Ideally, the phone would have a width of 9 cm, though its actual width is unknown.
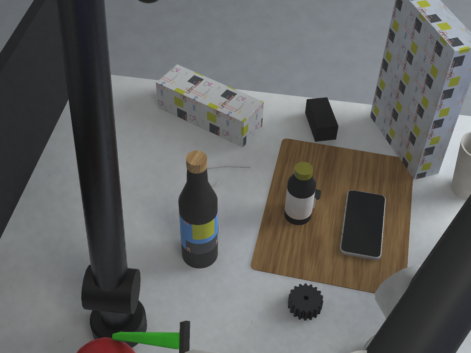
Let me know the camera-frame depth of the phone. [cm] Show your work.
True span ≈ 6.9 cm
Edge pixels: (343, 222), (383, 227)
Apparent span = √((383 - 343)² + (227 - 222)²) = 40 px
Focal length ≈ 680 px
Depth = focal length · true span / apparent span = 680 · 6.9 / 40 = 117.3 cm
